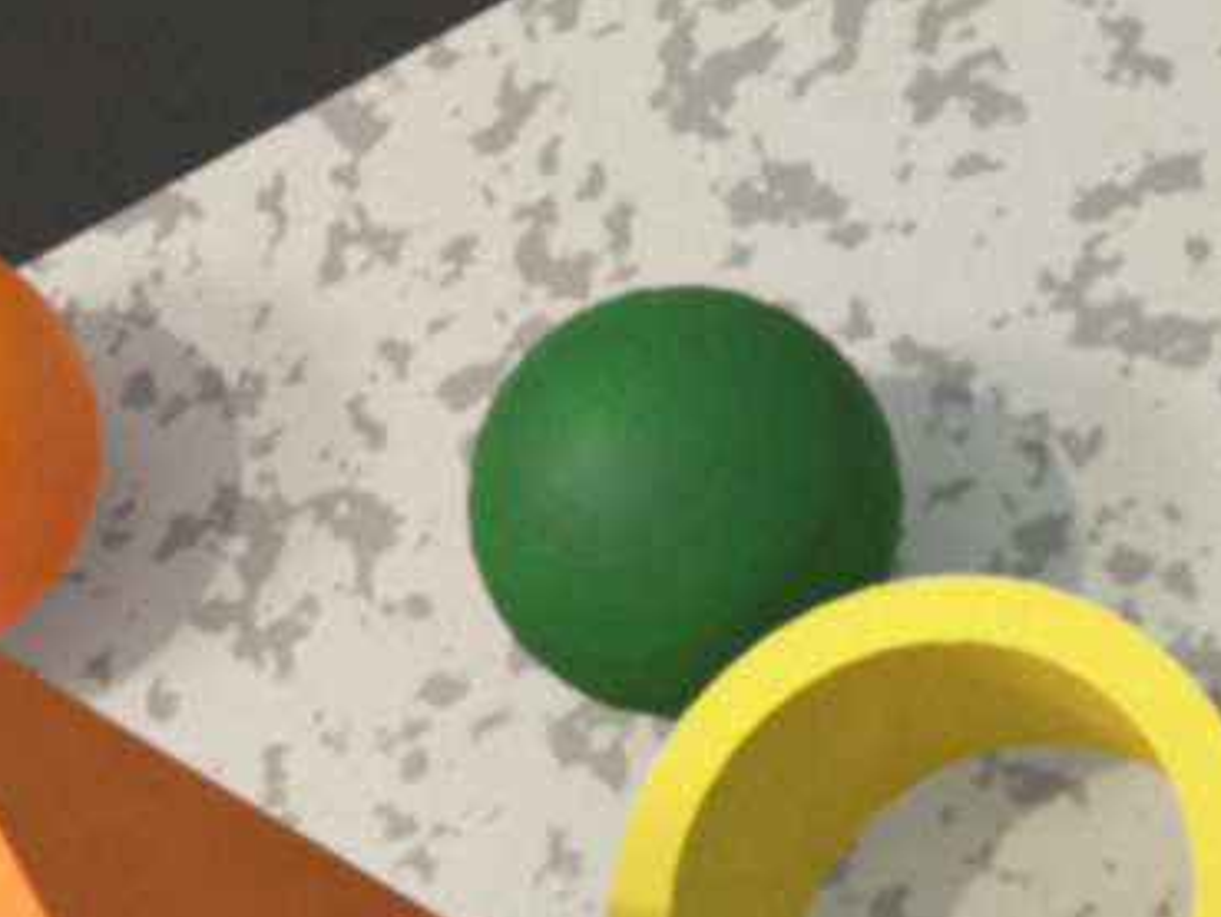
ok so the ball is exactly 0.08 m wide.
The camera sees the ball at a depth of 0.62 m.
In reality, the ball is 0.08 m wide.
